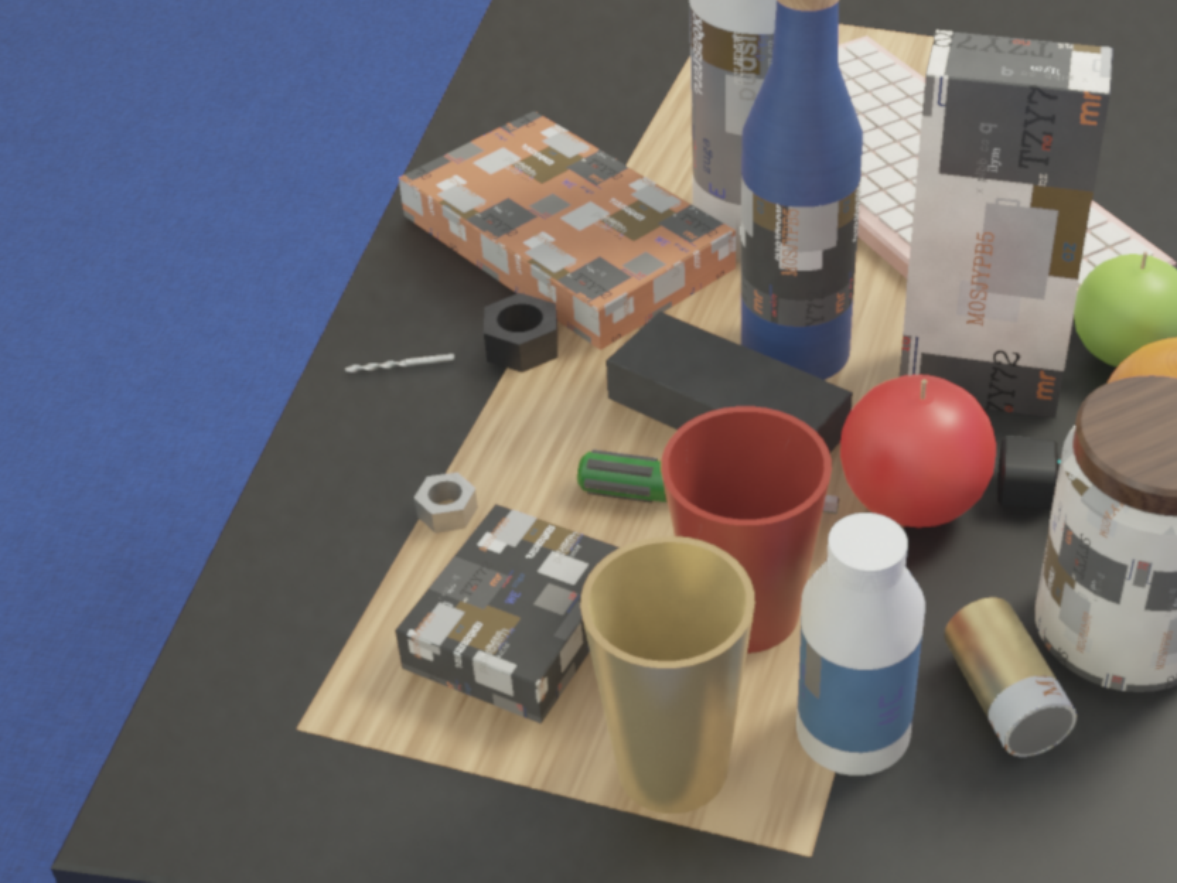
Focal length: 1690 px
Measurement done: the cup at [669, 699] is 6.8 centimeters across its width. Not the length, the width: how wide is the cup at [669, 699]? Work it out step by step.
True size = 6.8 cm (given)
No estimate is needed, so the answer is 6.8 cm.
